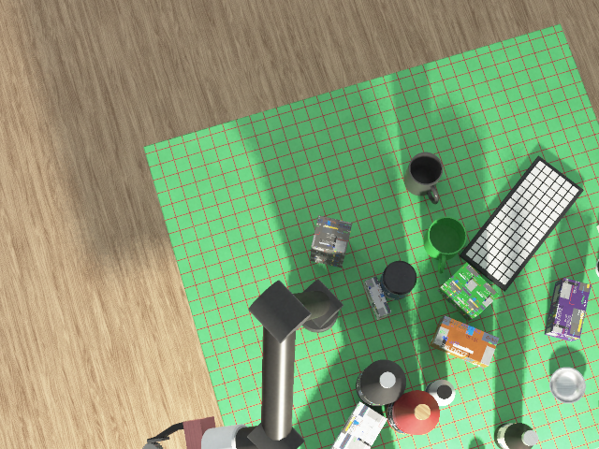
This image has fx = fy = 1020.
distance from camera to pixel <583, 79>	10.3 ft
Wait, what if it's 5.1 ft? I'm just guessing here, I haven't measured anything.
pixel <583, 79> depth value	10.3 ft
